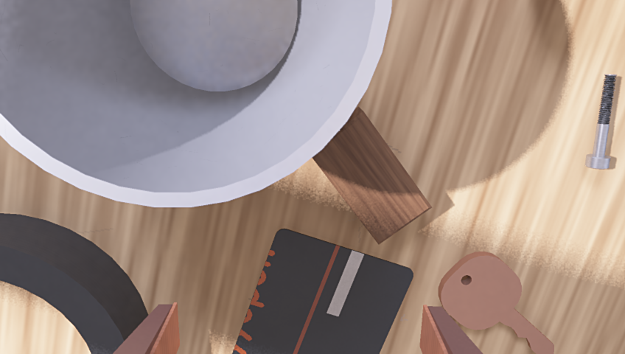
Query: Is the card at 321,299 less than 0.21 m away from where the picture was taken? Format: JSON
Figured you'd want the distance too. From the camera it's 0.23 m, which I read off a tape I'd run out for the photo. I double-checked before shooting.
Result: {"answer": false}
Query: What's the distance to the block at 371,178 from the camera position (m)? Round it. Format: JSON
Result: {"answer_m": 0.2}
